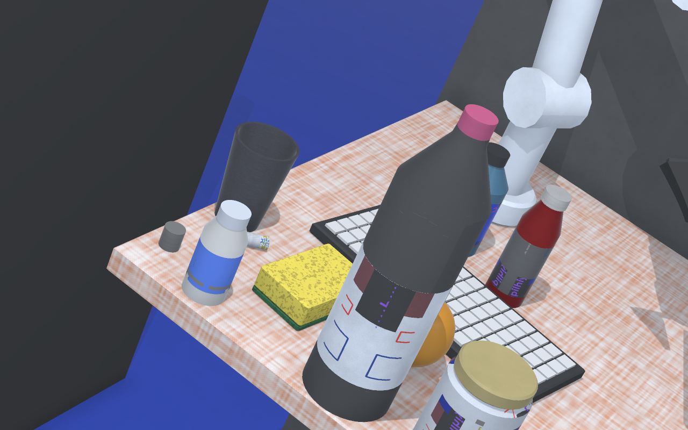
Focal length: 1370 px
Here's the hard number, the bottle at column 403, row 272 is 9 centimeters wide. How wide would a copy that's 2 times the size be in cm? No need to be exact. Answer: 18 centimeters
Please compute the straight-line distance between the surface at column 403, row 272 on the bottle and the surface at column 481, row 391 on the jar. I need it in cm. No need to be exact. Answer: 13 centimeters
